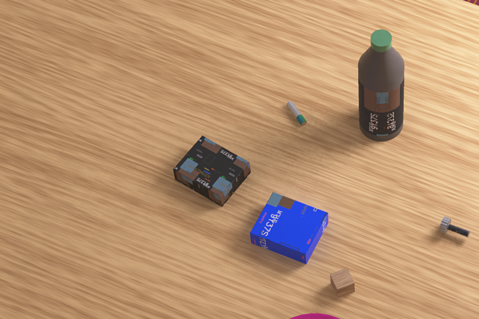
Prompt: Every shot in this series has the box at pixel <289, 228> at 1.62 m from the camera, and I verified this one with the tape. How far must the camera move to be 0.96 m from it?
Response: 0.66 m.

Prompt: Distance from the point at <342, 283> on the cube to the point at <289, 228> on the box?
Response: About 0.08 m.

